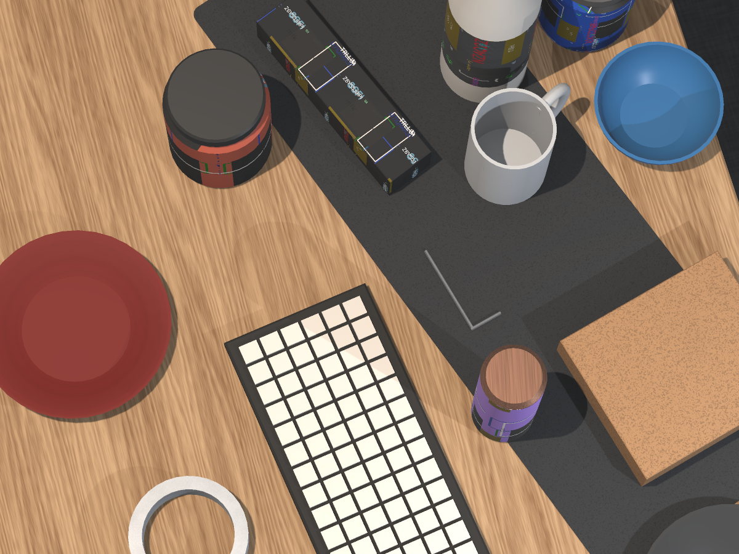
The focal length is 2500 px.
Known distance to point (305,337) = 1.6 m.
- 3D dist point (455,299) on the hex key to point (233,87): 0.2 m.
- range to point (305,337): 1.6 m.
